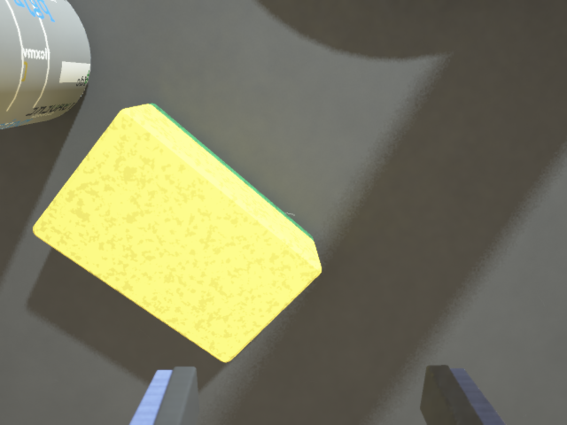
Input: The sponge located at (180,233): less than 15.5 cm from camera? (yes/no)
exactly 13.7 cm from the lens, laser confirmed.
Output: yes
